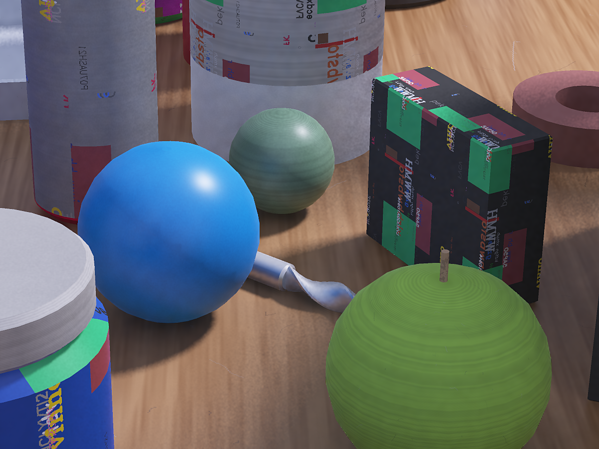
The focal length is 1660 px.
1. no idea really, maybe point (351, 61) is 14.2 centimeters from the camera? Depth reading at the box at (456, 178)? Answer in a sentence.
The depth at the box at (456, 178) is 61.2 centimeters.
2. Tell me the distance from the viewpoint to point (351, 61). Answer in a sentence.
The camera is separated from point (351, 61) by 72.4 centimeters.
